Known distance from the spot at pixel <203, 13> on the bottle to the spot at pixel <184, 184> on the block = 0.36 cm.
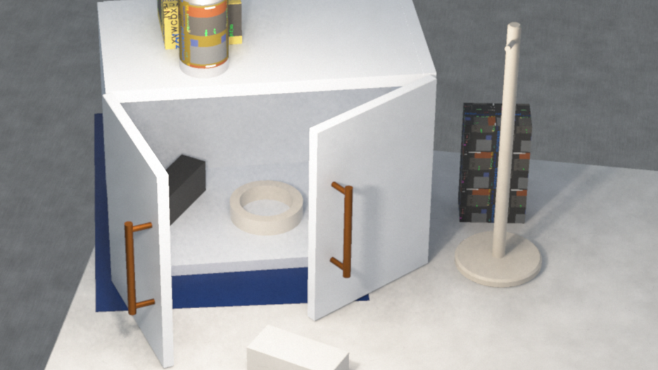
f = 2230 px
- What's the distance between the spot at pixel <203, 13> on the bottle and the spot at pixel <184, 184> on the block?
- That 0.36 cm doesn't fit this picture. I'd estimate 0.36 m.
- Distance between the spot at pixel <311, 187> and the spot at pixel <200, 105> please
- Estimated: 0.38 m.
